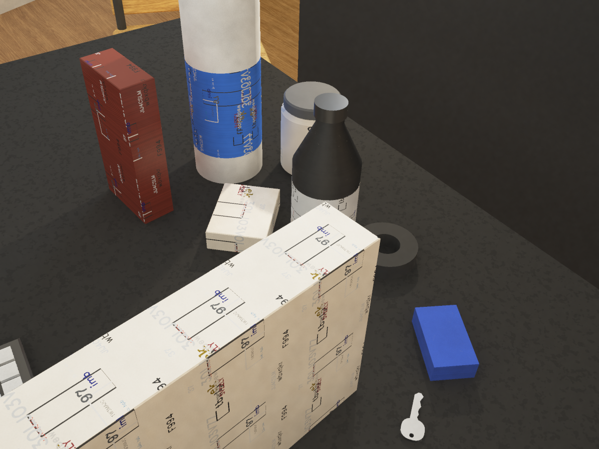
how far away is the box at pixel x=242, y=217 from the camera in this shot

695 millimetres

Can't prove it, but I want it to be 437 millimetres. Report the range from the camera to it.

695 millimetres

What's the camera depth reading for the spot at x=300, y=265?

411 millimetres

